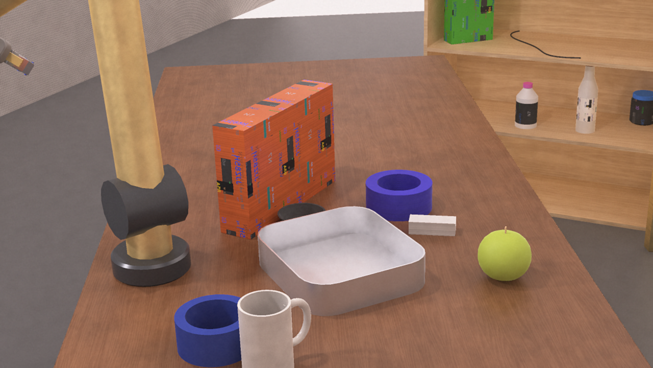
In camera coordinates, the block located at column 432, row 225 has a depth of 154.8 centimetres.
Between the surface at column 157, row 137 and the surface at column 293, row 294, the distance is 30.4 centimetres.
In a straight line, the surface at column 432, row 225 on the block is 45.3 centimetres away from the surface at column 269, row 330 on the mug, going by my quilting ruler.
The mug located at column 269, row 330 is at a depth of 109.4 centimetres.
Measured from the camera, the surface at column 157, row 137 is 132.3 centimetres away.
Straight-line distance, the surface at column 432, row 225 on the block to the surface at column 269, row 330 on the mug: 45.3 centimetres.
